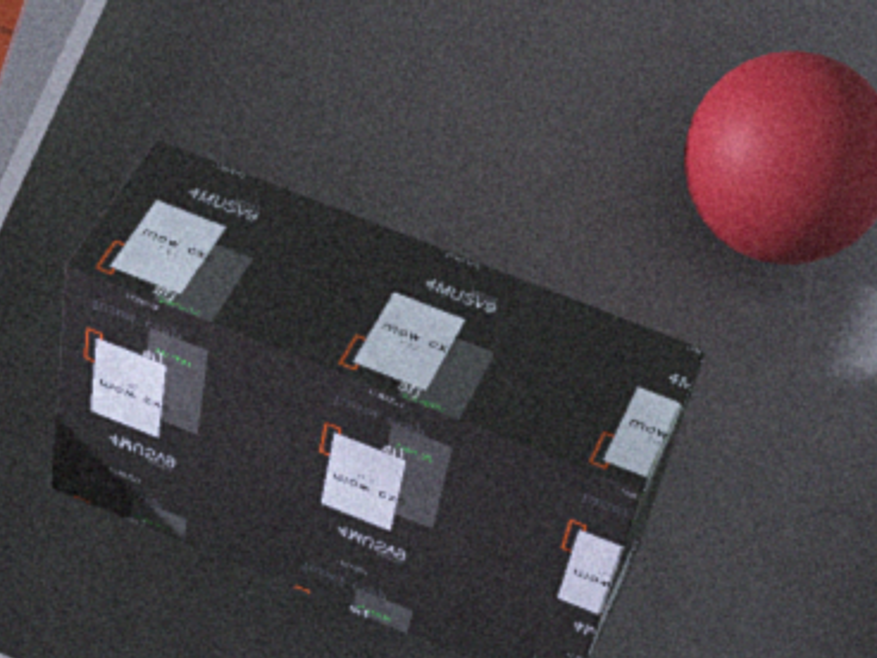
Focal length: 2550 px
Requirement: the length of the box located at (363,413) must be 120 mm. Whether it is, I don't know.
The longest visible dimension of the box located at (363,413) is 168 mm.
